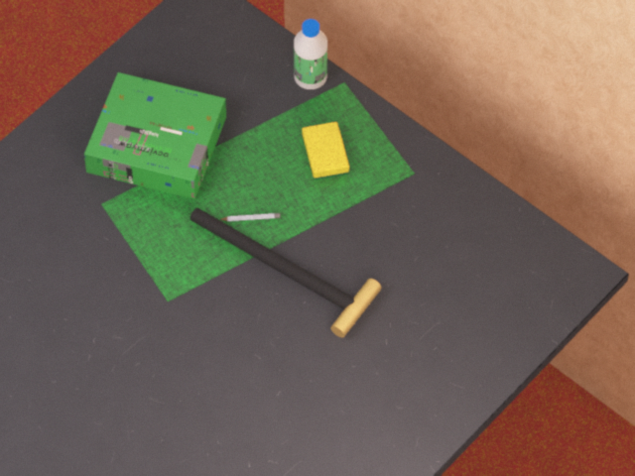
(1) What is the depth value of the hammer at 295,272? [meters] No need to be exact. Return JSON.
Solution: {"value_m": 4.2}
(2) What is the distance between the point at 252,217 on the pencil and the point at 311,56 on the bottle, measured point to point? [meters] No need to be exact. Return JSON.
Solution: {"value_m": 0.3}
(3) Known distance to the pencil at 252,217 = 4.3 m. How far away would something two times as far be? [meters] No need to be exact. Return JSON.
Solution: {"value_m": 8.6}
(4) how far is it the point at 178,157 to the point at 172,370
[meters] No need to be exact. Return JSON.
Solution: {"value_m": 0.4}
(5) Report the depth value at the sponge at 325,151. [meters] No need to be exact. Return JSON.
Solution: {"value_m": 4.4}
